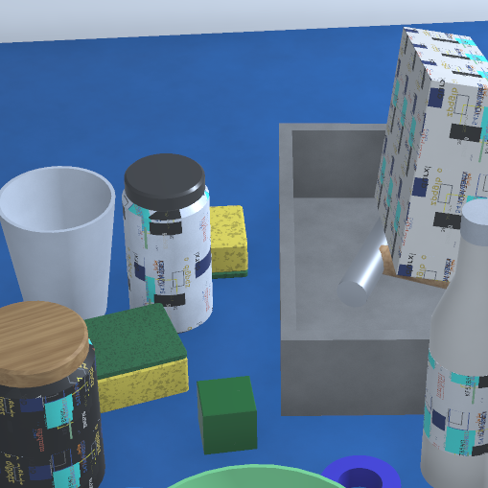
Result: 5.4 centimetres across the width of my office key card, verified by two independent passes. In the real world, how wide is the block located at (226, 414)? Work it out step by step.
Depth ≈ 115.9 cm
Edge pixels: (199, 418), (256, 412)
Apparent size = √((256 − 199)² + (418 − 412)²) = 57 px
Focal length ≈ 1600 px
Physical size = depth × apparent size ÷ focal length = 115.9 × 57 ÷ 1600 = 4.1 cm
